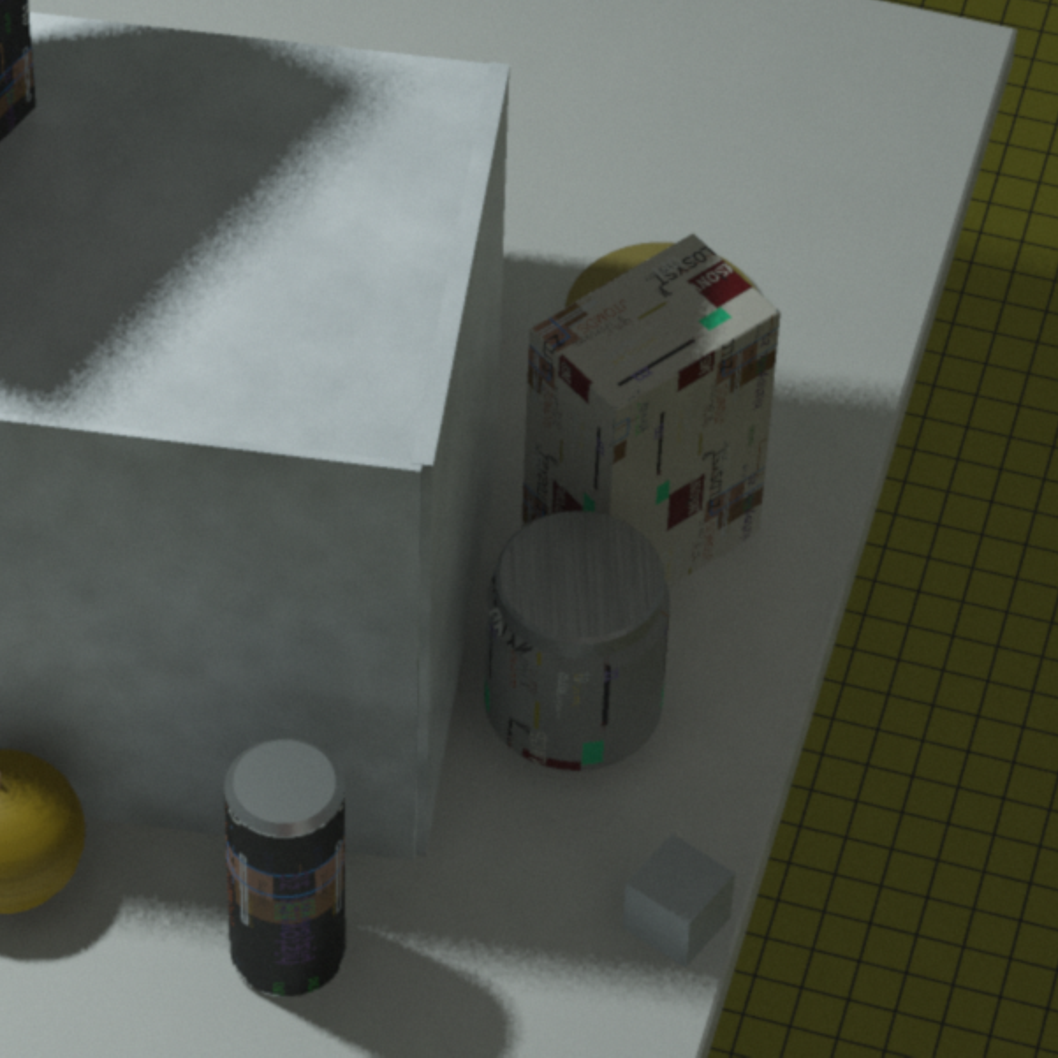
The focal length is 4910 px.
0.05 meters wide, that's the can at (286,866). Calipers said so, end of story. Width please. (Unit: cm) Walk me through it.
Physical size = 5.0 cm (given)
No estimate is needed, so the answer is 5.0 cm.
